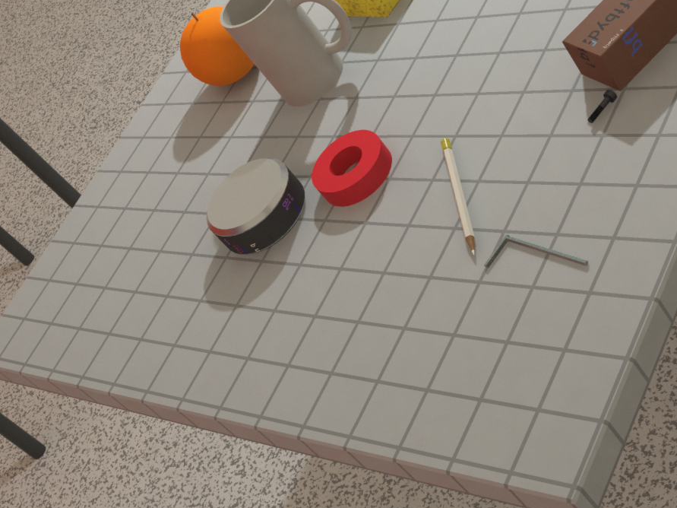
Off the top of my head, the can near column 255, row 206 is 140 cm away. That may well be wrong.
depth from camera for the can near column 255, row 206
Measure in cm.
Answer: 104.1
